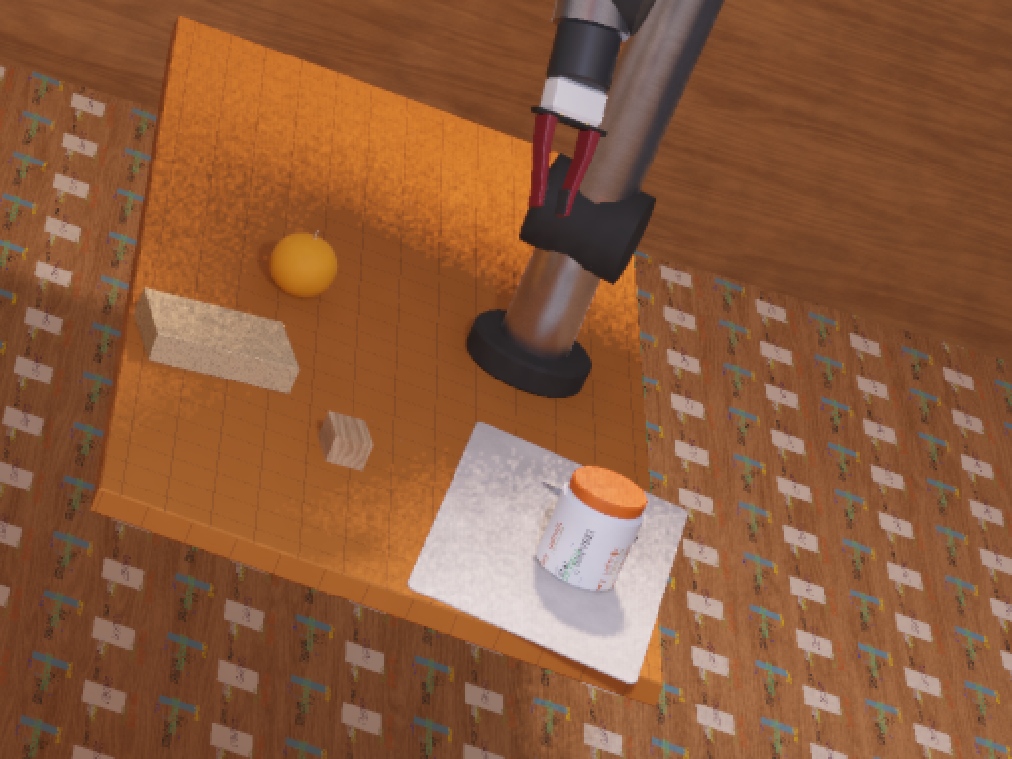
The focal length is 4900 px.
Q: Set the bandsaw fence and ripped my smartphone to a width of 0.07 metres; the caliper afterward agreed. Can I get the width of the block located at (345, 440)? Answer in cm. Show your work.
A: Distance ≈ 510.2 cm
Opposite edges: (319, 433), (371, 447)
Size in the image = √((371 − 319)² + (447 − 433)²) = 54 px
Real size = distance × size in the image ÷ focal length = 510.2 × 54 ÷ 4900 = 5.6 cm
